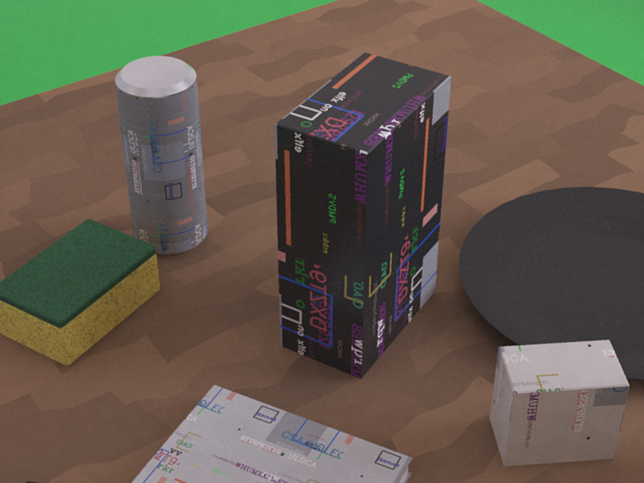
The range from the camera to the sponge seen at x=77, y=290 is 72.8 centimetres.
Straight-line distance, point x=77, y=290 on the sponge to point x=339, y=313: 16.8 centimetres.
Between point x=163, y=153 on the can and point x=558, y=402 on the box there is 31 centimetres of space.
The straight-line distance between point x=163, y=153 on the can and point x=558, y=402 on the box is 31 centimetres.
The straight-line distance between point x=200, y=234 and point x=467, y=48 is 38.6 centimetres.
